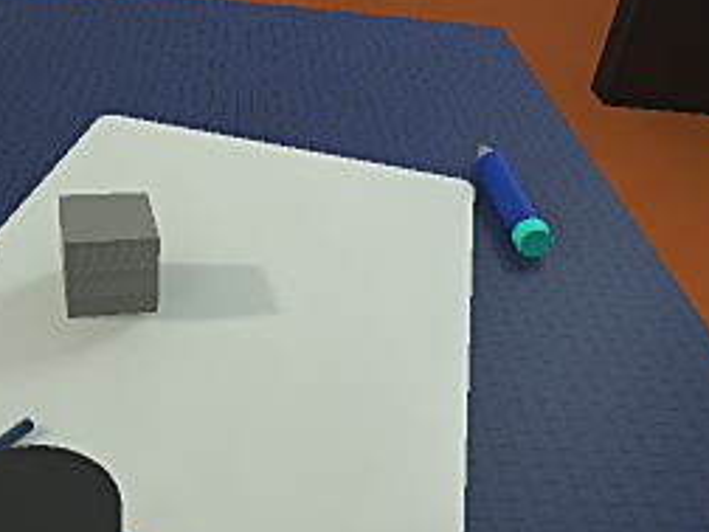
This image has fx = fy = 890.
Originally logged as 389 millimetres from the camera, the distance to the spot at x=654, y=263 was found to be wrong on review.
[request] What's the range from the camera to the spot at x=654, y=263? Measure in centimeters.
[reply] 49
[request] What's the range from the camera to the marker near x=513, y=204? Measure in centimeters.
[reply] 48.7
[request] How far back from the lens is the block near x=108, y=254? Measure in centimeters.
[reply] 36.2
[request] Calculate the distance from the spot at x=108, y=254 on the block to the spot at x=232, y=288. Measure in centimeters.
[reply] 6.8
